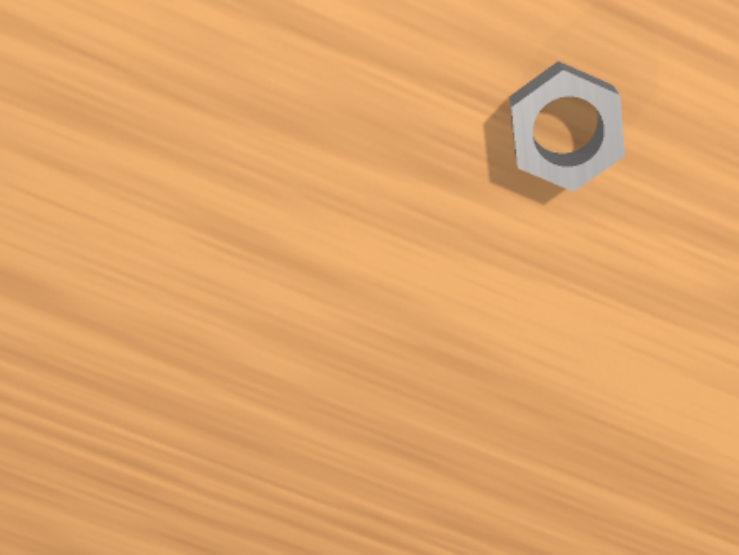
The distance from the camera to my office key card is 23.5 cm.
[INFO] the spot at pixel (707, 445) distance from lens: 19 cm.
